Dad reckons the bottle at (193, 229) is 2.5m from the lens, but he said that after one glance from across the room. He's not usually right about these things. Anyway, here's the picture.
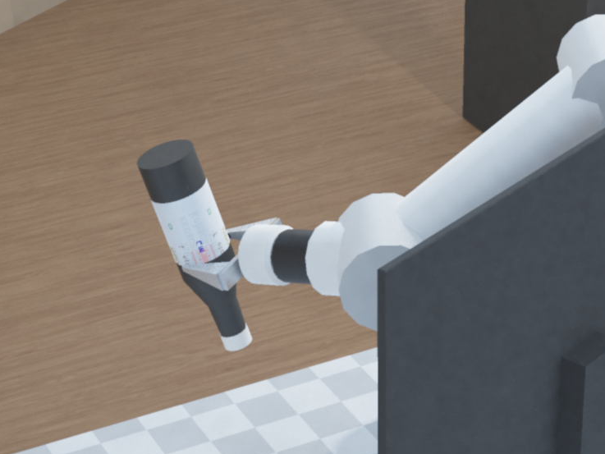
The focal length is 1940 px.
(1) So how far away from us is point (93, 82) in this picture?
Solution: 4.7m
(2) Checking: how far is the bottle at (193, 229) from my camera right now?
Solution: 2m
